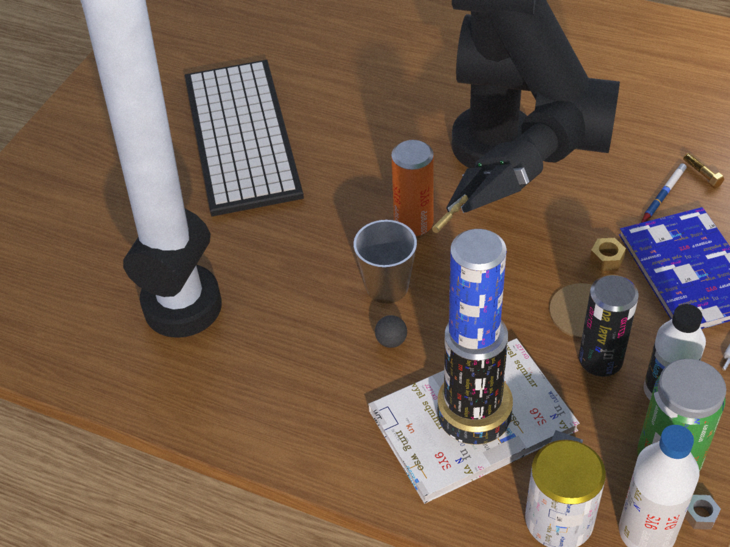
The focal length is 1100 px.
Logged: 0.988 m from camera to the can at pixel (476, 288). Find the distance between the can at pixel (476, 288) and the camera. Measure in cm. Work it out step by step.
Depth ≈ 98.8 cm (from the question)
No estimate is needed, so the answer is 98.8 cm.
